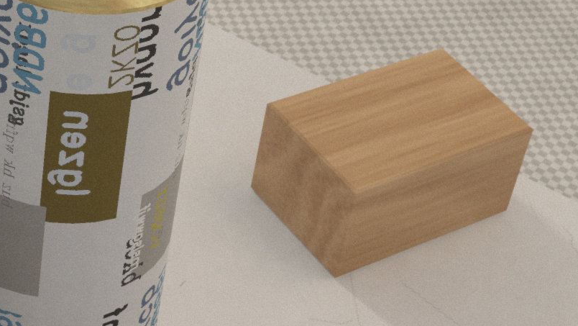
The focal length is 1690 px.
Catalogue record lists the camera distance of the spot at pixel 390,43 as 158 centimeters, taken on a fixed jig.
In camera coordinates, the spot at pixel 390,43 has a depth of 158 centimeters.
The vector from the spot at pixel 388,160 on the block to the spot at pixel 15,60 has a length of 14 centimeters.
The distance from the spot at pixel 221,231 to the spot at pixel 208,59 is 7 centimeters.
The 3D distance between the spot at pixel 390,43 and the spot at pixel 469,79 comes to 115 centimeters.
